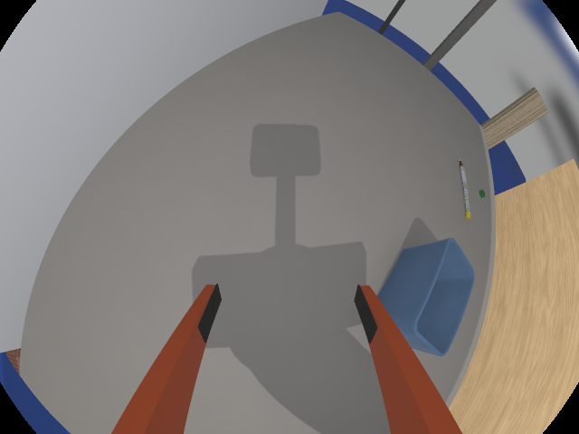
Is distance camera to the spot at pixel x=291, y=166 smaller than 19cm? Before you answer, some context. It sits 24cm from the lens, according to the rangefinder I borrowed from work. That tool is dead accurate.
No
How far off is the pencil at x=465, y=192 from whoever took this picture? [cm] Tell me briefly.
The pencil at x=465, y=192 is at a depth of 32.4cm.
